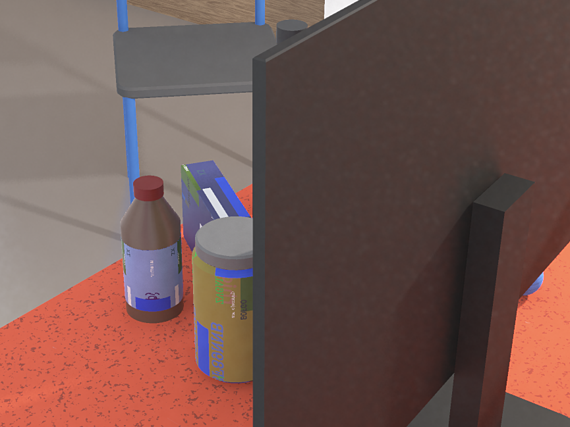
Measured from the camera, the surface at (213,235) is 1050 millimeters away.
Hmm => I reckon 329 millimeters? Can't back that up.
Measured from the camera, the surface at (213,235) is 1050 millimeters away.
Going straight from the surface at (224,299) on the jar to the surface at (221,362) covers 74 millimeters.
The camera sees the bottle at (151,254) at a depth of 1133 millimeters.
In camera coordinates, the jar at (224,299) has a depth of 1037 millimeters.
